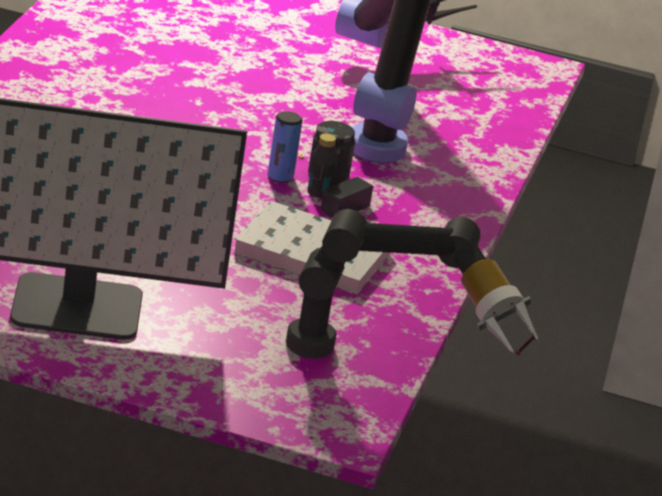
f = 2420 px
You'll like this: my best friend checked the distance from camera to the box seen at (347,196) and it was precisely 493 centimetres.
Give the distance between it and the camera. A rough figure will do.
493 centimetres
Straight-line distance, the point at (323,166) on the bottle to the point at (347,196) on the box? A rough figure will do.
9 centimetres
